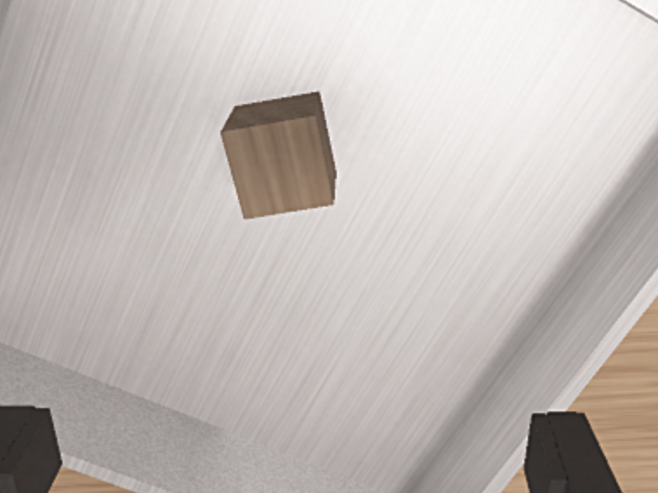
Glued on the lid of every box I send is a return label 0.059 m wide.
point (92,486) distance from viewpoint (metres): 0.31
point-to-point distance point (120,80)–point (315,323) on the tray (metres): 0.1
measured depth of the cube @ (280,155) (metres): 0.22
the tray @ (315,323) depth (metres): 0.27
